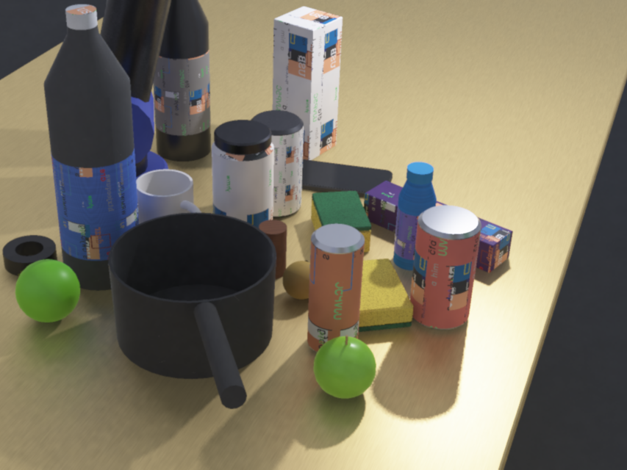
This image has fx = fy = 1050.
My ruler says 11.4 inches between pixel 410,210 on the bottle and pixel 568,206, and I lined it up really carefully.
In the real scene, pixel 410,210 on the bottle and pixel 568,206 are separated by 11.4 inches, point to point.
